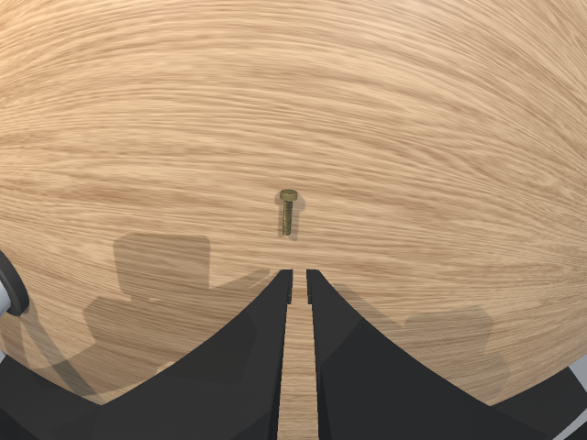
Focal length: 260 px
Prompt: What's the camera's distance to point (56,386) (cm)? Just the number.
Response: 33.9

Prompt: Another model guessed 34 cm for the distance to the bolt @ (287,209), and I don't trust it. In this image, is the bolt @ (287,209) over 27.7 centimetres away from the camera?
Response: No.

